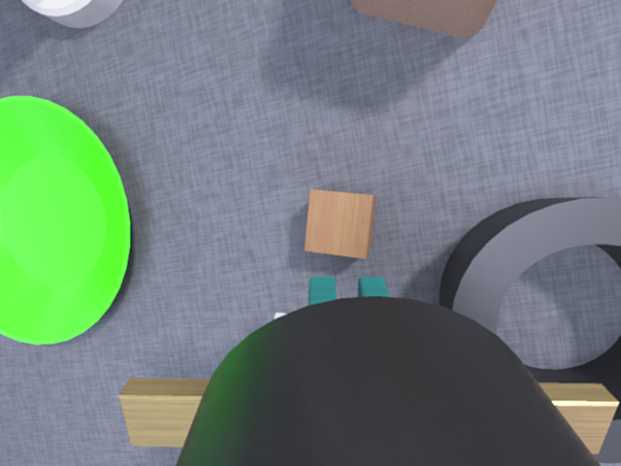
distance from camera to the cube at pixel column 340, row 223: 187 mm.
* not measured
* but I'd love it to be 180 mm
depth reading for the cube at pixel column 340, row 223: 187 mm.
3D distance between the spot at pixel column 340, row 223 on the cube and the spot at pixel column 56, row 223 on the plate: 217 mm.
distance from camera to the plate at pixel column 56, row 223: 265 mm.
